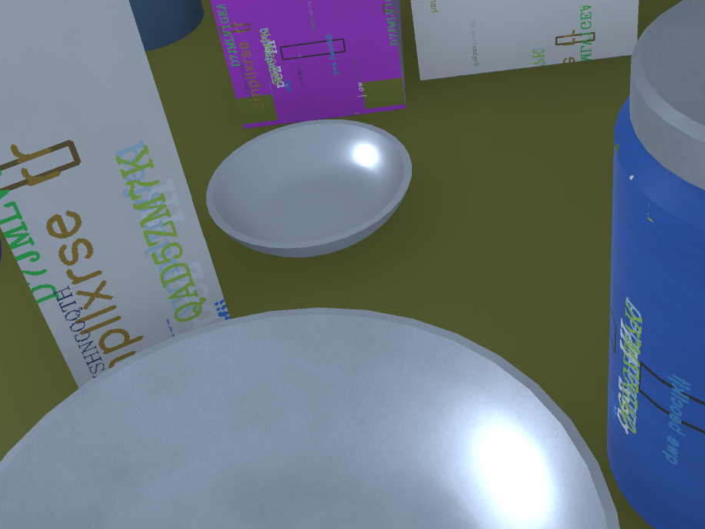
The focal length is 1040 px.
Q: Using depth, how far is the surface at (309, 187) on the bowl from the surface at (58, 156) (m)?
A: 0.141
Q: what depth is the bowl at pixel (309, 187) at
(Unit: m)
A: 0.426
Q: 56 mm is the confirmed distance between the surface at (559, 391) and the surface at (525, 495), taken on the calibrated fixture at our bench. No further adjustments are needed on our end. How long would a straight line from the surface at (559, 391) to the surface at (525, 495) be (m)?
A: 0.056
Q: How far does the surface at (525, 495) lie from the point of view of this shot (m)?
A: 0.288
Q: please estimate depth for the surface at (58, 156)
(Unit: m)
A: 0.305
